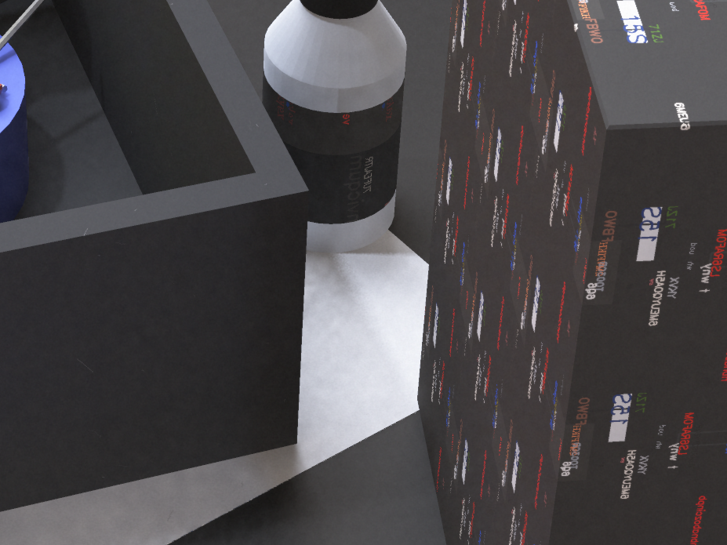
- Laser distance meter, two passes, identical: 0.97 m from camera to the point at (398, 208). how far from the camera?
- 0.97 m
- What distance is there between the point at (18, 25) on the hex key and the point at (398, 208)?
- About 0.148 m
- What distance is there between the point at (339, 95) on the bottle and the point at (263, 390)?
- About 0.108 m
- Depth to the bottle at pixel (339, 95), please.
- About 0.903 m
